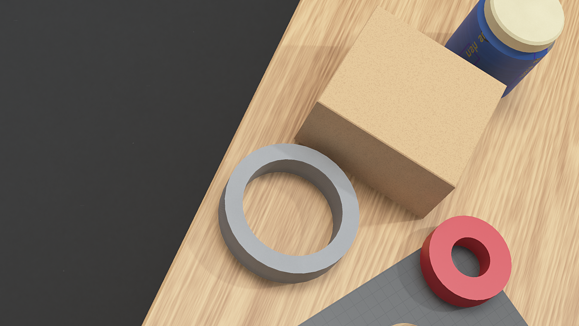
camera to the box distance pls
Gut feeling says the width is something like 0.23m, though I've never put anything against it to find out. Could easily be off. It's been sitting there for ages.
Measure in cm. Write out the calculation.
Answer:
Real span ≈ 11.8 cm
Opposite edges: (335, 71), (470, 156)
Apparent span = sqrt((470 - 335)^2 + (156 - 71)^2) = 160 px
Focal length ≈ 1040 px
Distance = focal length * real span / apparent span = 1040 * 11.8 / 160 = 76.7 cm
